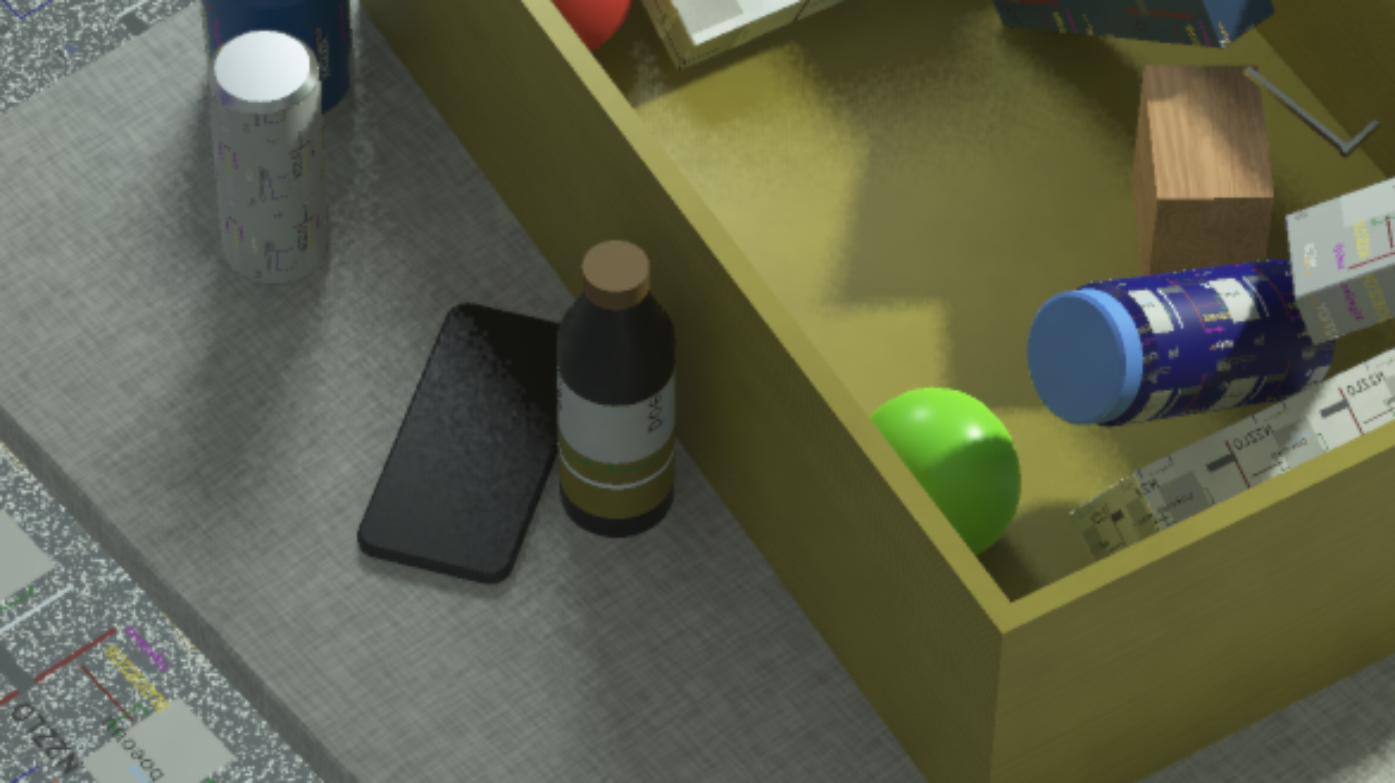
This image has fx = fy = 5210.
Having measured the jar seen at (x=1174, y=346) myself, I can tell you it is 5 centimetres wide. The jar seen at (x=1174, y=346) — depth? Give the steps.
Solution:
Real size = 5.0 cm (your figure)
Edge pixels: (1169, 273), (1190, 412)
Apparent size = √((1190 - 1169)² + (412 - 273)²) = 141 px
Depth = focal length · real size / apparent size = 5210 · 5.0 / 141 = 184.8 cm
